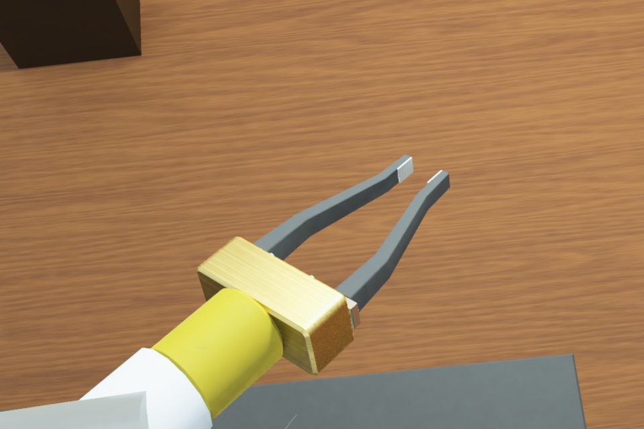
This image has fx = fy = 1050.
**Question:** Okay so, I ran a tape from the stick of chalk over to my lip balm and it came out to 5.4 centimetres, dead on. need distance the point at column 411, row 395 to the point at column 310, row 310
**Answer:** 32.9 centimetres

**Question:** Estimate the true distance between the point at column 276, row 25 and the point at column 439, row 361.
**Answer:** 70.3 centimetres

